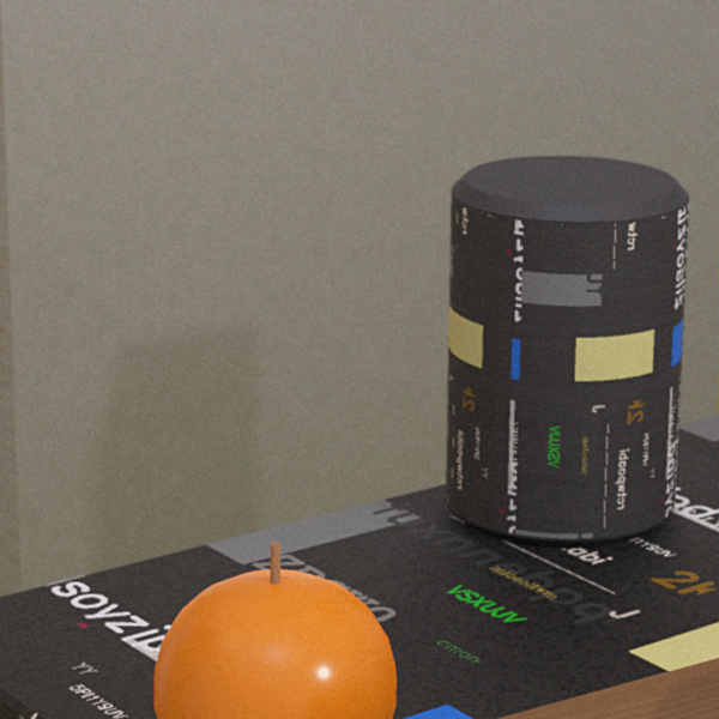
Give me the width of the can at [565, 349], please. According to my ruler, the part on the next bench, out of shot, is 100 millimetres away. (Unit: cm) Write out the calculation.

Depth: about 80.5 cm
Edges: (449, 350), (681, 354)
Size in the image = sqrt((681 - 449)^2 + (354 - 350)^2) = 232 px
Focal length: about 2590 px
True size = depth * size in the image / focal length = 80.5 * 232 / 2590 = 7.2 cm
